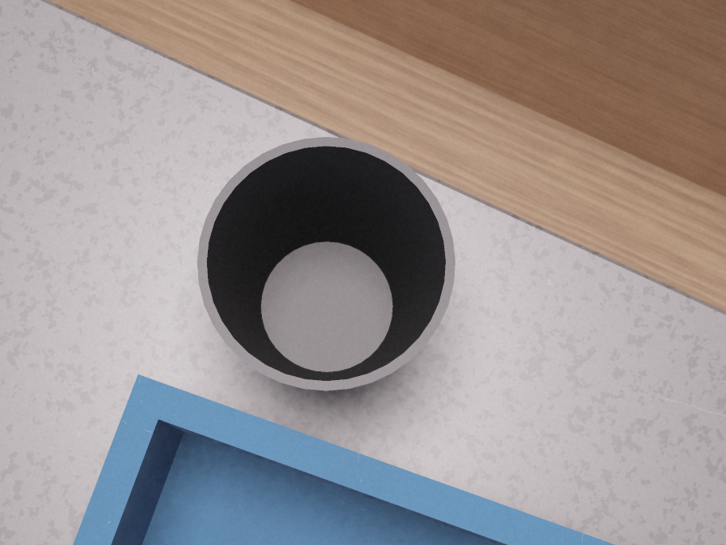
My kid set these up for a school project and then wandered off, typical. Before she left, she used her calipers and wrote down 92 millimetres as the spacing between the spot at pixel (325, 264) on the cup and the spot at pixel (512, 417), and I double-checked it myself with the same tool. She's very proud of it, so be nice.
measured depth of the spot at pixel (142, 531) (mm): 448
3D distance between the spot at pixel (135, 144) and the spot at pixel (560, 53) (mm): 740
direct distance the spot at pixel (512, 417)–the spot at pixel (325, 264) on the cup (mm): 92
